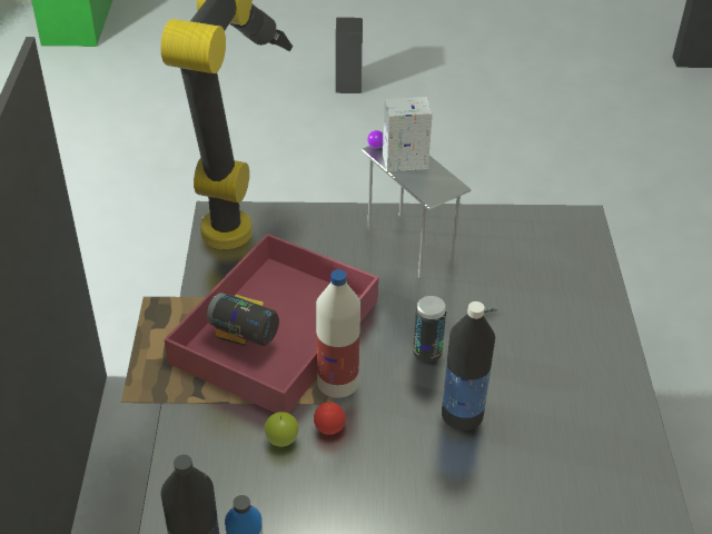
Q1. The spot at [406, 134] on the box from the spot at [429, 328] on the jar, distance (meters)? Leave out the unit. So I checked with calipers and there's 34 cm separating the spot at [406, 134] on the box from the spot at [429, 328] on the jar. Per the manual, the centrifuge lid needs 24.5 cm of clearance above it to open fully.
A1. 0.34

